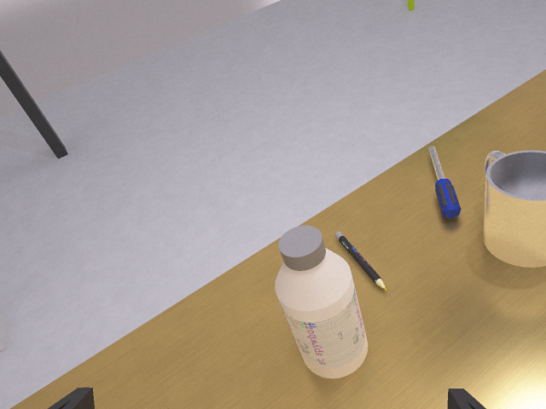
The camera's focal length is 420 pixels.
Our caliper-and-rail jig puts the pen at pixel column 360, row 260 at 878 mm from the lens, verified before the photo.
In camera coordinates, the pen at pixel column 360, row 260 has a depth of 878 mm.
